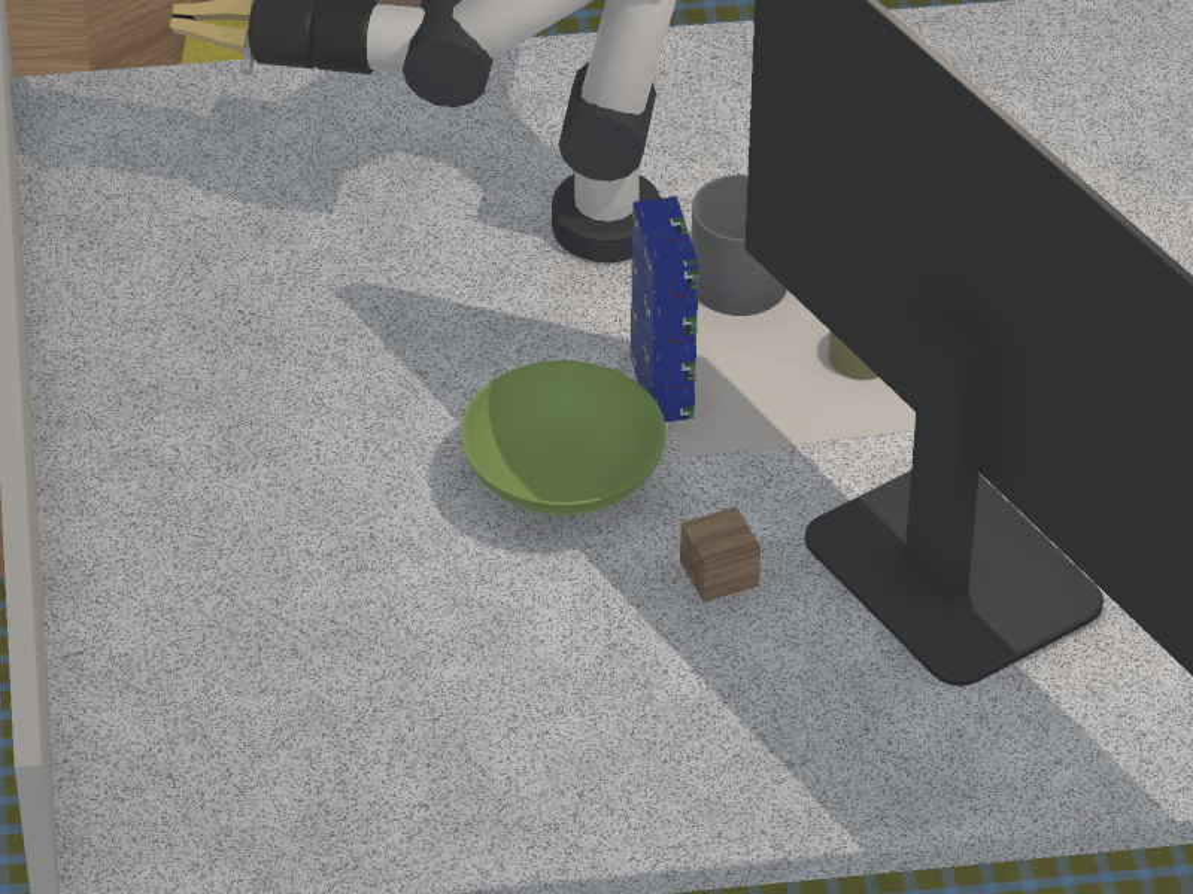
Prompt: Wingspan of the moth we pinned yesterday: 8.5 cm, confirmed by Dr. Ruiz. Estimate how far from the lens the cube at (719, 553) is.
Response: It's roughly 374 cm from the lens.

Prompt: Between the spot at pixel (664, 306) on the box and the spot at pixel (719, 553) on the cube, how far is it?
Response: About 23 cm.

